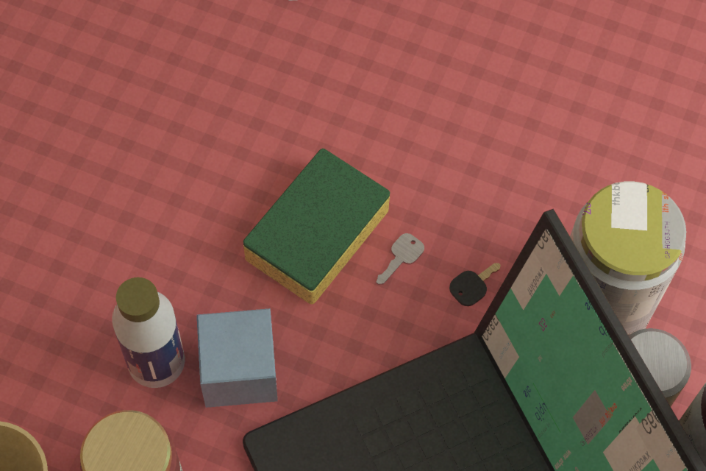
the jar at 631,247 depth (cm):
102.8
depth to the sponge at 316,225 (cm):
116.2
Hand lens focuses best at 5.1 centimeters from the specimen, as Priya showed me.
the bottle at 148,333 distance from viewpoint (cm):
104.6
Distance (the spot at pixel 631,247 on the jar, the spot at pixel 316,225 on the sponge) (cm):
26.7
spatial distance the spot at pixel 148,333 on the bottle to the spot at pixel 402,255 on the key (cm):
24.4
